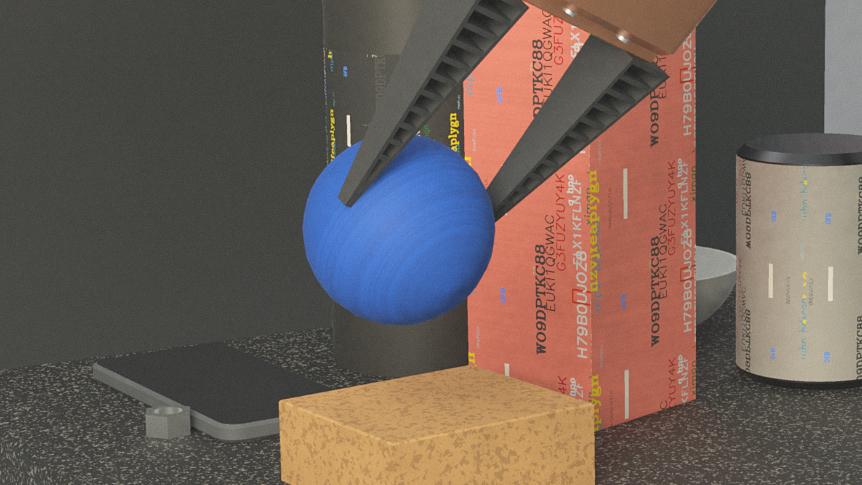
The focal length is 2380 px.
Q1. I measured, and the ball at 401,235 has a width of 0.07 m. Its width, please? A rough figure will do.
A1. 0.07 m

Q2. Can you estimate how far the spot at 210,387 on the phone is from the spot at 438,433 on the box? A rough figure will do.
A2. Around 0.23 m

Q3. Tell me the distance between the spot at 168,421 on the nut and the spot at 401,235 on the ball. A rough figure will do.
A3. Around 0.3 m

